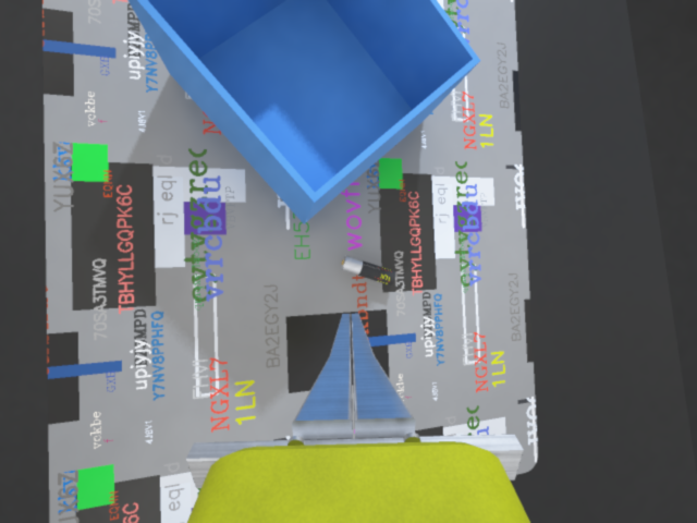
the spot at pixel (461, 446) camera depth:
8 cm
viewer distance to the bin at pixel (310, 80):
27 cm
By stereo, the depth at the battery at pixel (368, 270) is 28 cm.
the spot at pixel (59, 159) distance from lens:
24 cm
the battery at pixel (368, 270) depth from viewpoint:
28 cm
